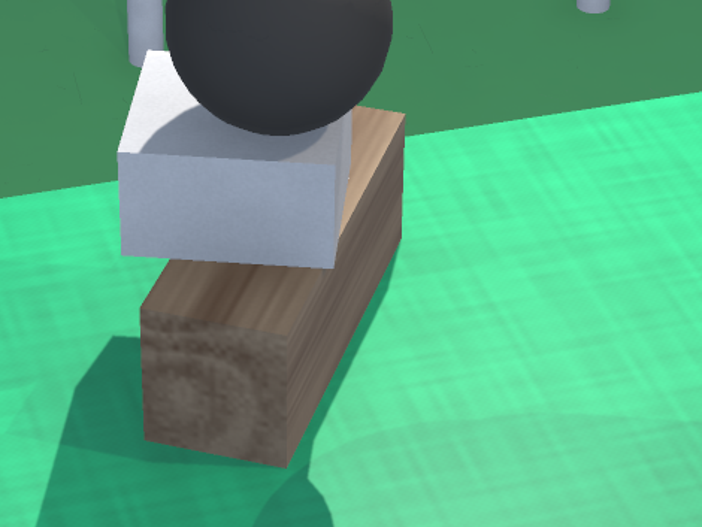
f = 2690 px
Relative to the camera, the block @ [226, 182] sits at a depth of 50.9cm.
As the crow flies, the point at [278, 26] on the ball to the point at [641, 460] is 11.3cm.
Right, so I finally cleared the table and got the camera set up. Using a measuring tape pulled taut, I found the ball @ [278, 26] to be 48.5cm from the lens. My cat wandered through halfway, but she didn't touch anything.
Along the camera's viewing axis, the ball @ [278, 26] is 48.5cm out.
